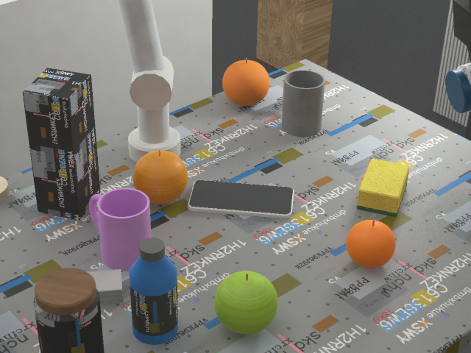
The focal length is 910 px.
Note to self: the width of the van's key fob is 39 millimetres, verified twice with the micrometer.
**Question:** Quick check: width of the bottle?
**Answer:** Roughly 56 millimetres.

